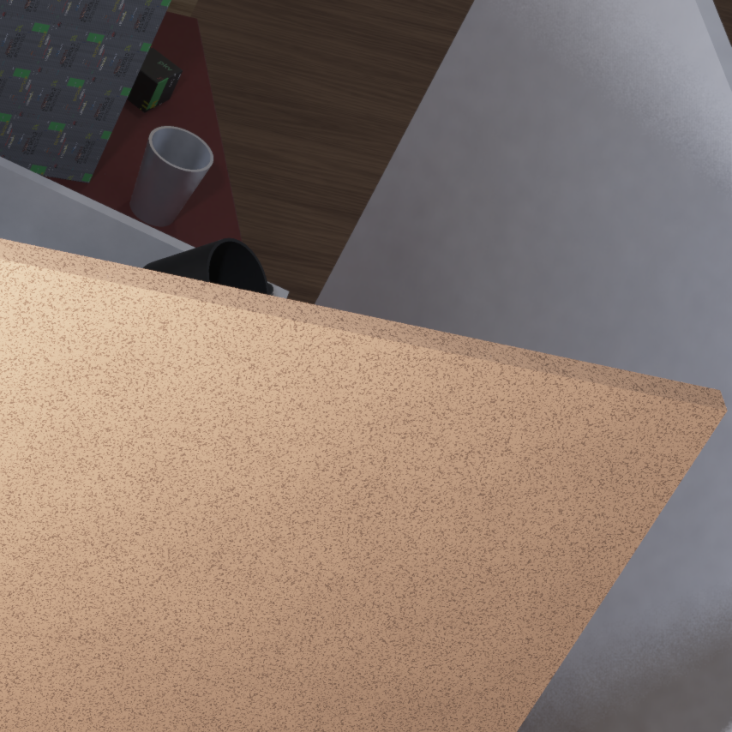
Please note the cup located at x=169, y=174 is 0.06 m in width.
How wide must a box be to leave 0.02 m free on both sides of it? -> 0.1 m.
